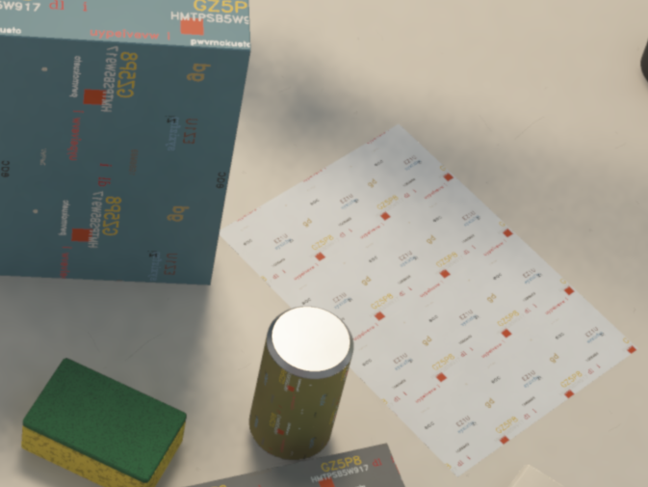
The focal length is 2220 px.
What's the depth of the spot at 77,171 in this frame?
5.6 ft
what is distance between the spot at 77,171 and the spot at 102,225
0.2 ft
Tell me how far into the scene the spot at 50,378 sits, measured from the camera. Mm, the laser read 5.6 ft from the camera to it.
5.6 ft
